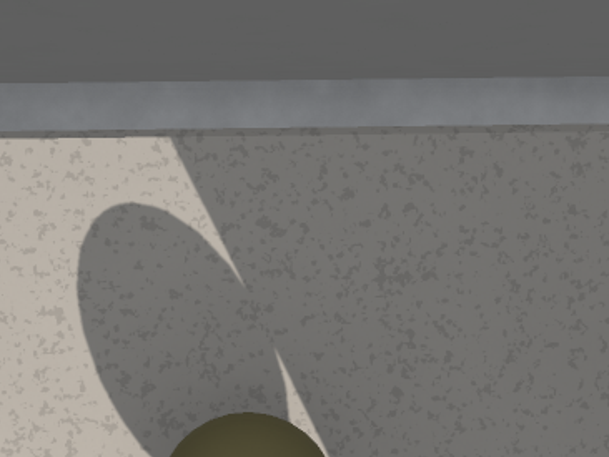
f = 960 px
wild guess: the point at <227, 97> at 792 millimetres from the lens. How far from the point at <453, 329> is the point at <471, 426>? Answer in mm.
24

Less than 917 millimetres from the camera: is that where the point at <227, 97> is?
No

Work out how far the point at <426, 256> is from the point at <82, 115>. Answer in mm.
916

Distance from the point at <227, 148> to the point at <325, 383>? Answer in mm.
60

